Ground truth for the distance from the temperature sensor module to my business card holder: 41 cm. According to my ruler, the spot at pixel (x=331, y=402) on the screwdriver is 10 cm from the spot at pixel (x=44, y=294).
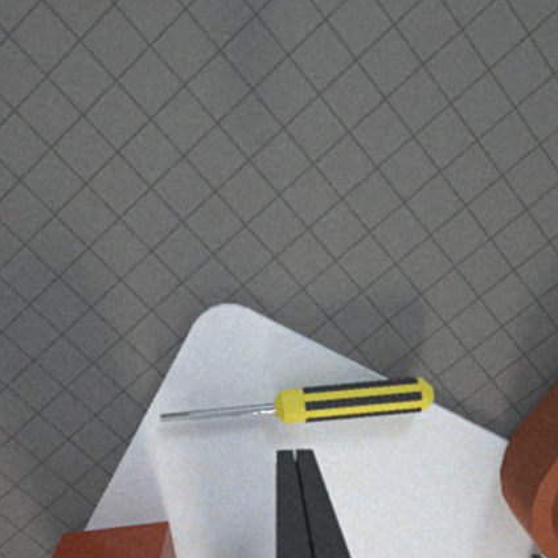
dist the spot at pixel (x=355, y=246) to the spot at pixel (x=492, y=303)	5 cm
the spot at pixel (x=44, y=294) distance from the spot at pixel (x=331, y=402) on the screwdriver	10 cm
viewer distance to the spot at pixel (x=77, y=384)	17 cm
